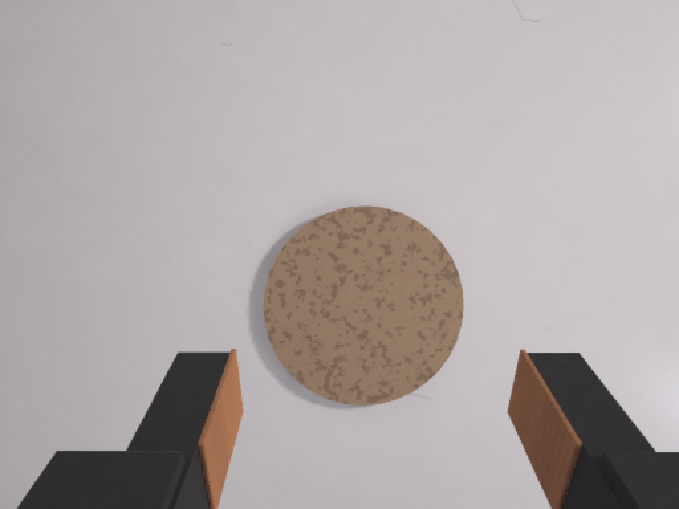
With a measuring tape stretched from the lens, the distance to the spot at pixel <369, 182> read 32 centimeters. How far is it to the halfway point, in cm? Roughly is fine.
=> 16 centimeters
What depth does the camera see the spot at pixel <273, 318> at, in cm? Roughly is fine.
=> 32 centimeters
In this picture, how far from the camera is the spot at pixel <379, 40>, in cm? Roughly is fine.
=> 32 centimeters
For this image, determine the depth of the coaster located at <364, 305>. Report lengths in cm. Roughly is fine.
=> 32 centimeters
